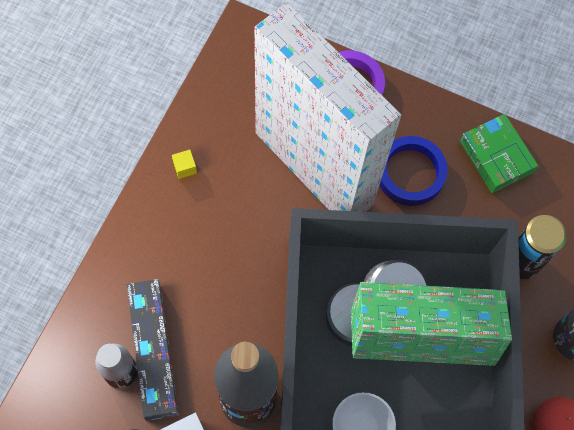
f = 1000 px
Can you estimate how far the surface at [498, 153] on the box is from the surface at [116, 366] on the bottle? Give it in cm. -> 63cm
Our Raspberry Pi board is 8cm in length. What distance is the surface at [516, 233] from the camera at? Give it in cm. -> 132cm
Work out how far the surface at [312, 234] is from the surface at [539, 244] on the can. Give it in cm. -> 30cm
